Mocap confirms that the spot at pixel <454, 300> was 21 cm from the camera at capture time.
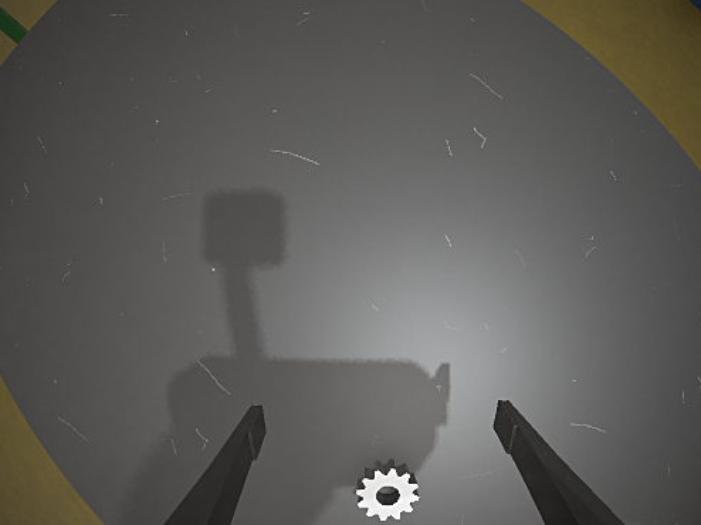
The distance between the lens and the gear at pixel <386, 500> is 19 cm.
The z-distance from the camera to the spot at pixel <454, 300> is 21 cm.
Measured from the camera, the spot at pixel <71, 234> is 23 cm away.
